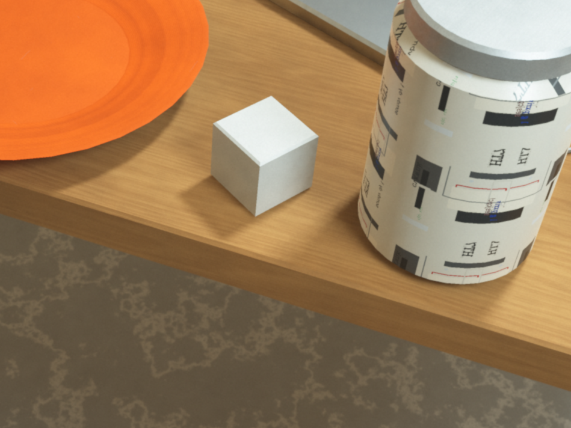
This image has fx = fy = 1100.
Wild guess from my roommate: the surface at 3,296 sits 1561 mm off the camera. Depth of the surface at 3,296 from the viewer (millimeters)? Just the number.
1629
